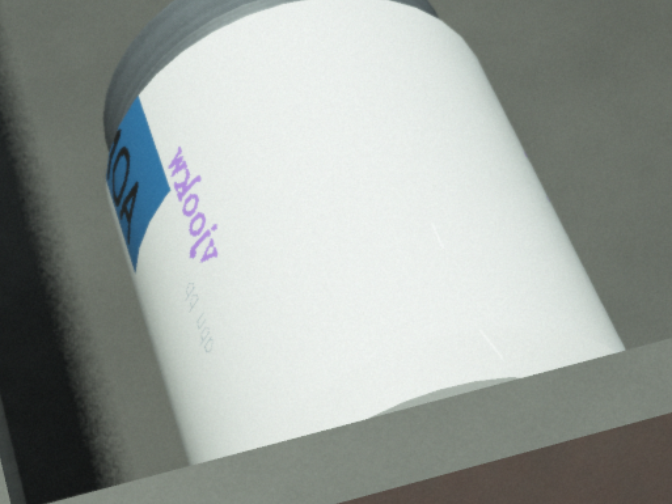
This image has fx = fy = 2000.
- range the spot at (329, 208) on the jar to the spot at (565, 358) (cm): 4.9
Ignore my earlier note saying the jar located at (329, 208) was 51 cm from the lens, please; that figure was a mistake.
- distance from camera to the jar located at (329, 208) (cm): 35.3
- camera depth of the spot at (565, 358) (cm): 34.1
